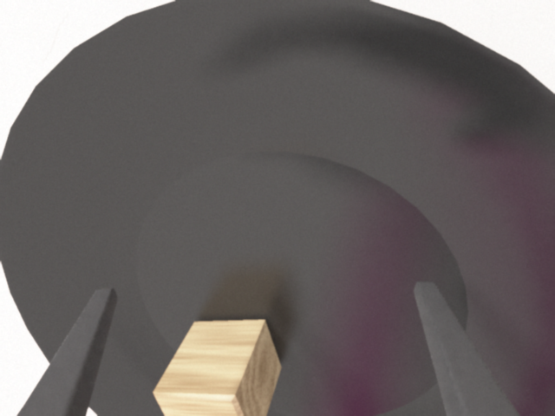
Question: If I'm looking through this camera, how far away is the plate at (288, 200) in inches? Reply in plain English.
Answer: The plate at (288, 200) sits 6.3in from the camera.

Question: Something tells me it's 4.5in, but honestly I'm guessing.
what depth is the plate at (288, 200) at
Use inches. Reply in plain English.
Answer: The plate at (288, 200) is at a depth of 6.3in.

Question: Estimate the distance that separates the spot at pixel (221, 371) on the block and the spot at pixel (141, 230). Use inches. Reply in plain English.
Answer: The spot at pixel (221, 371) on the block and the spot at pixel (141, 230) are 2.6in apart.

